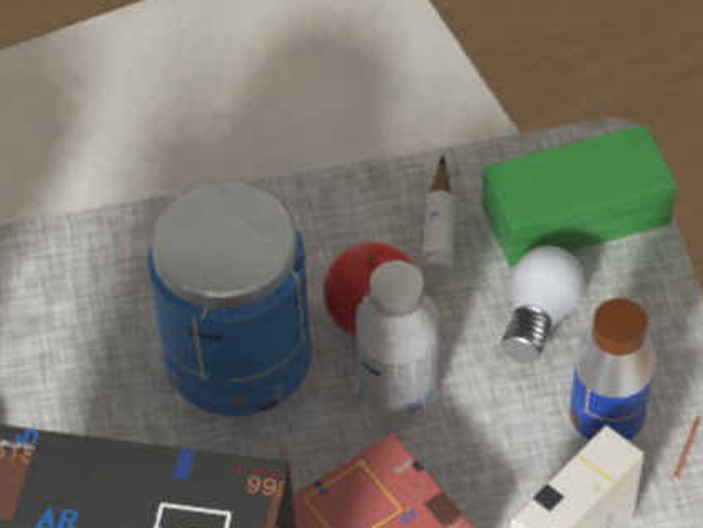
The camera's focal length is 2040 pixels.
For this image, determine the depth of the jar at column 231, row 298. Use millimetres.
1129
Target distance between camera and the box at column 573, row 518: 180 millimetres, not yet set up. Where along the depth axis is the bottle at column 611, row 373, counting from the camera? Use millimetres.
1138
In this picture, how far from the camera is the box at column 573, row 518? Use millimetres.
1094
